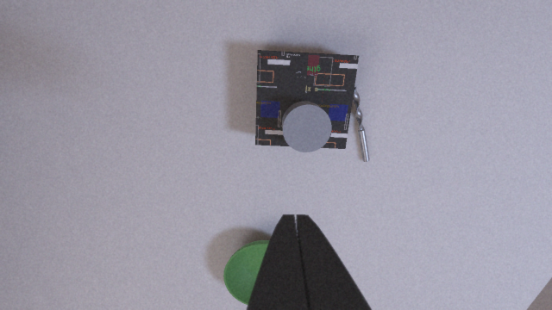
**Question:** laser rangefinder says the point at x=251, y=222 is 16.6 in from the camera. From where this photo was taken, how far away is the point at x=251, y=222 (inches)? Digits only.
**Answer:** 16.6

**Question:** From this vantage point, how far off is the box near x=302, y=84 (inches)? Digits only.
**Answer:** 11.9

